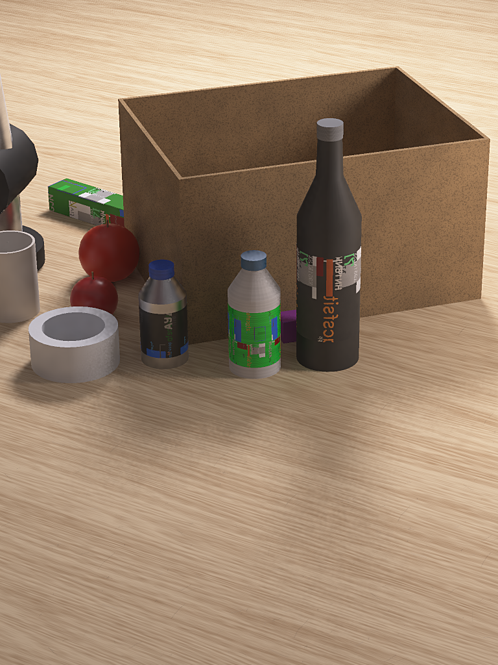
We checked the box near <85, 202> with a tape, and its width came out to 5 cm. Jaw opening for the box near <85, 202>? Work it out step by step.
Real span ≈ 5.0 cm (from the question)
Answer: 5.0 cm
